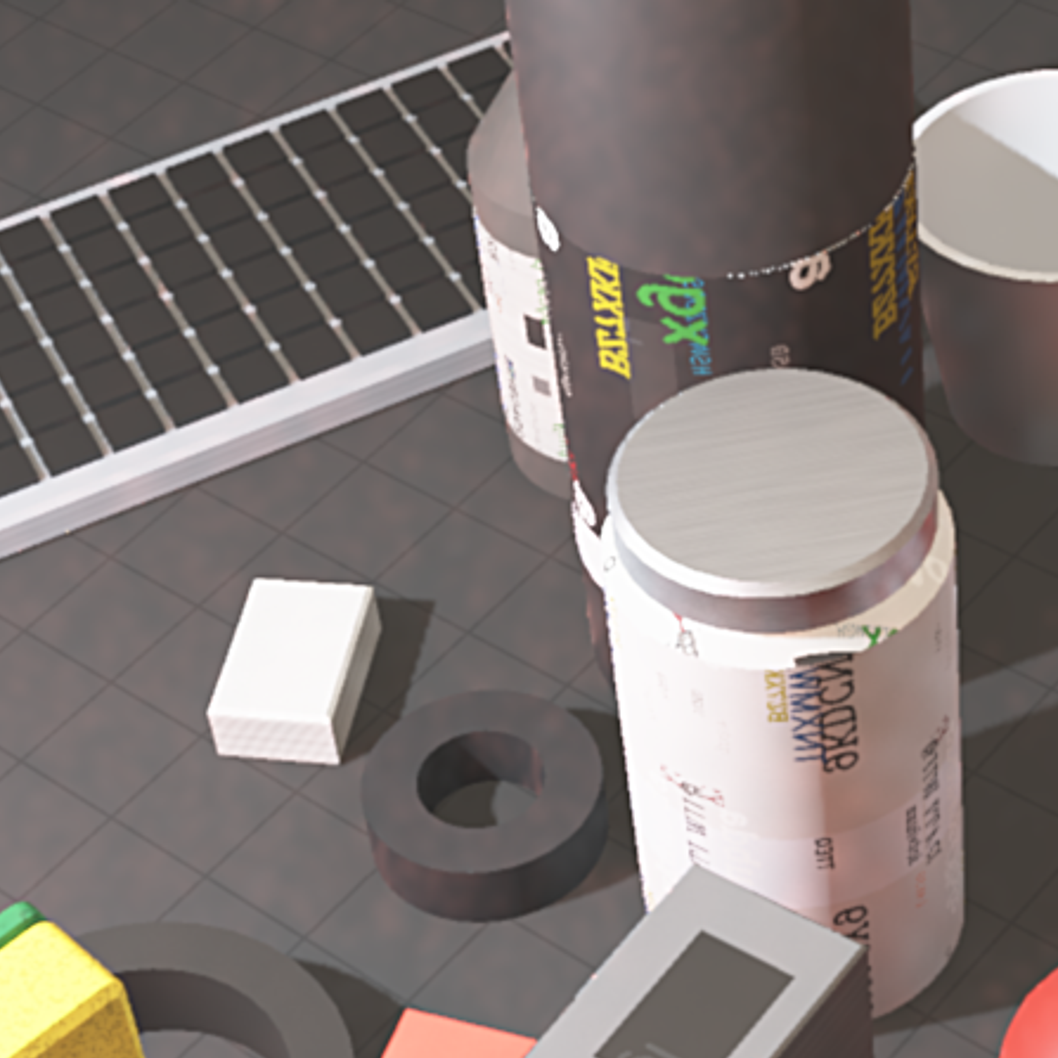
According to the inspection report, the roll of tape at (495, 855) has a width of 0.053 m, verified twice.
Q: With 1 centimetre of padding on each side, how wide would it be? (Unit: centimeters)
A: 7.3 centimetres
